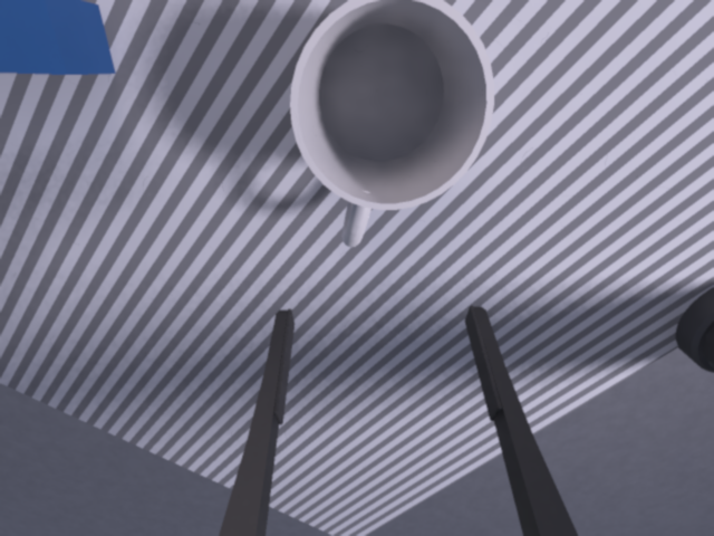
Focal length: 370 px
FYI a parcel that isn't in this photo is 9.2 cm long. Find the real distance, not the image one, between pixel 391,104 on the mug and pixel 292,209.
roughly 9.7 cm

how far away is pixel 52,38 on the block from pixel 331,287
roughly 21.6 cm

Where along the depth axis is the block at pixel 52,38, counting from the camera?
roughly 18.1 cm

